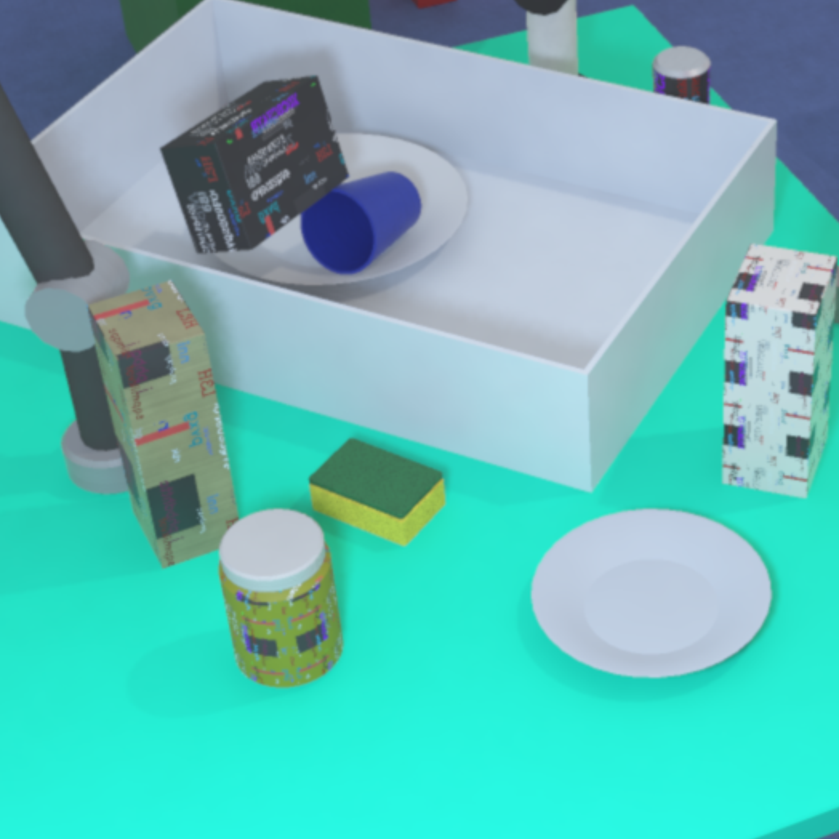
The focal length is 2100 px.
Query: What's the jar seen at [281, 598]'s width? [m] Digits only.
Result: 0.08
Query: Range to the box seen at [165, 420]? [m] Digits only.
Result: 1.54
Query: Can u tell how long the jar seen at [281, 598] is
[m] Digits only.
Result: 0.13
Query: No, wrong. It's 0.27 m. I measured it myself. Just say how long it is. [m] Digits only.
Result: 0.27
